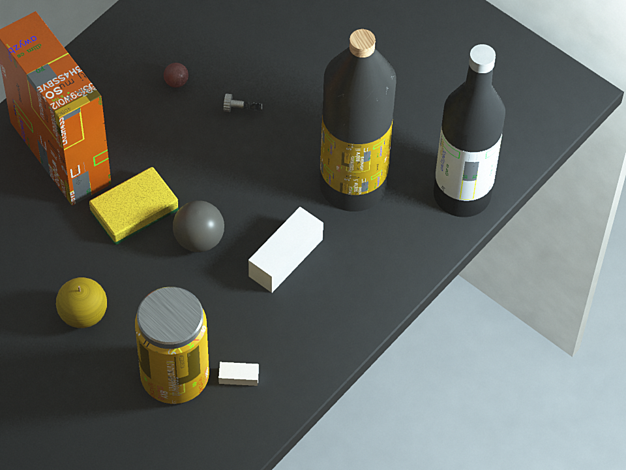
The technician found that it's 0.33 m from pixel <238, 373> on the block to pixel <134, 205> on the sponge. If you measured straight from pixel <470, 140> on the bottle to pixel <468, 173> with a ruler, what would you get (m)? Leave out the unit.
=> 0.09
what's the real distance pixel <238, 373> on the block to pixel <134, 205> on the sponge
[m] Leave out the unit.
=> 0.33
